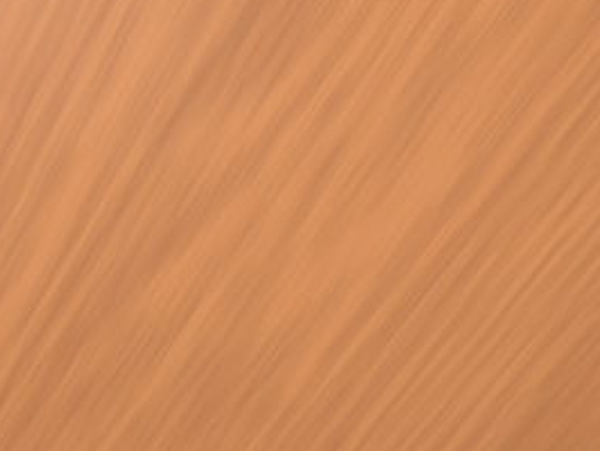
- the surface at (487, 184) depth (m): 0.102
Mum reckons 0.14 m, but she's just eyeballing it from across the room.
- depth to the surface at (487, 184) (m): 0.102
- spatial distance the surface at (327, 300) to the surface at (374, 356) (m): 0.013
